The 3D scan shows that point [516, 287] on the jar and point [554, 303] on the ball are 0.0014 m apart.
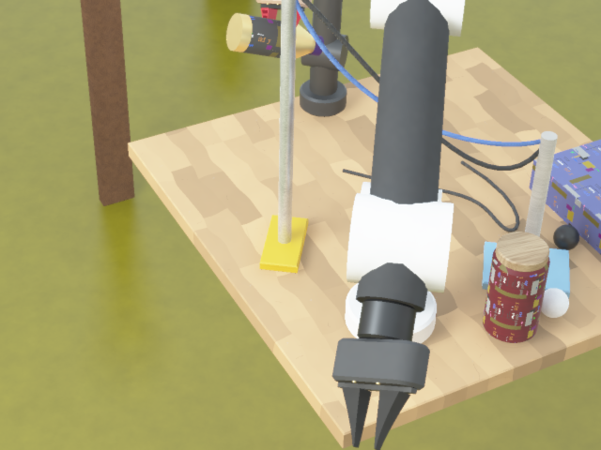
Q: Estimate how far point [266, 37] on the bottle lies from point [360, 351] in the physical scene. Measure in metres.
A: It comes to 0.62 m.
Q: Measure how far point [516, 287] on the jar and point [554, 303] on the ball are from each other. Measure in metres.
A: Roughly 0.11 m. The 0.0014 m figure must have the wrong number or unit.
